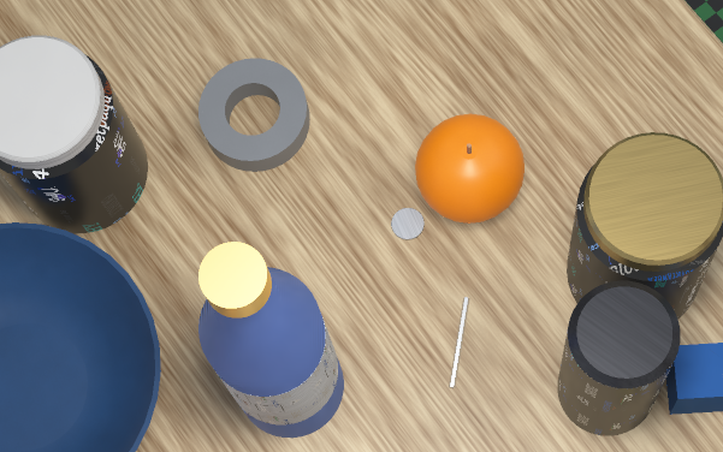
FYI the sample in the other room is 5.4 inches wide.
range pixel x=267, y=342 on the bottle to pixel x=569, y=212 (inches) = 10
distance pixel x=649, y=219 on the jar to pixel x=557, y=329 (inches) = 5.7
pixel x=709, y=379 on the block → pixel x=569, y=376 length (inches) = 3.4
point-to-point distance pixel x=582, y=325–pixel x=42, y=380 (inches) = 12.7
